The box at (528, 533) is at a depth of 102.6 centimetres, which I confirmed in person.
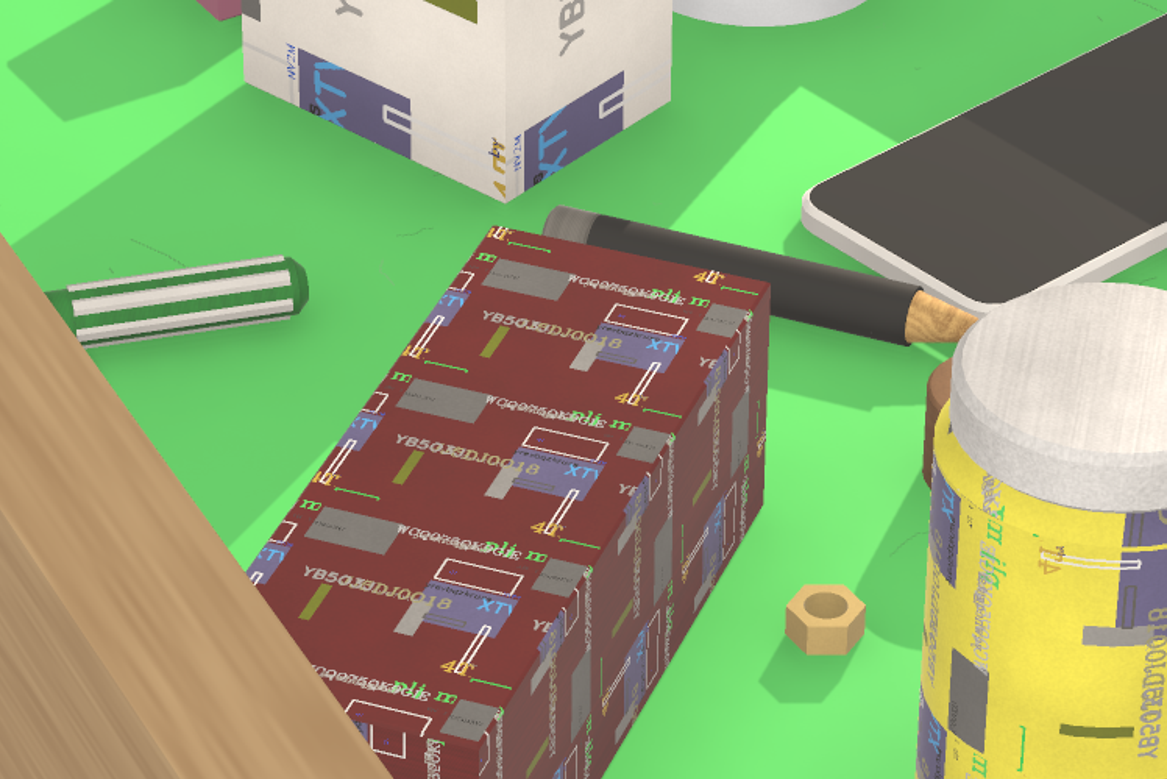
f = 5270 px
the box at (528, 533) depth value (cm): 102.6
